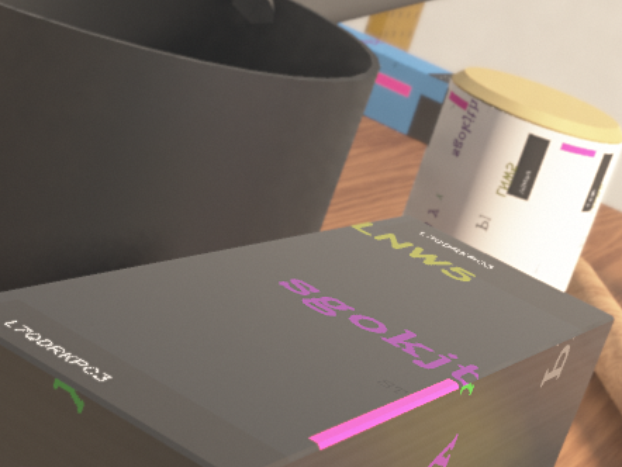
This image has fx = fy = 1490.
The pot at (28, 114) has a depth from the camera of 423 millimetres.
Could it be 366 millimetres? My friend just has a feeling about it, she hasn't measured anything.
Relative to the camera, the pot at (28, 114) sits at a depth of 423 millimetres.
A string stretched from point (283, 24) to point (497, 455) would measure 278 millimetres.
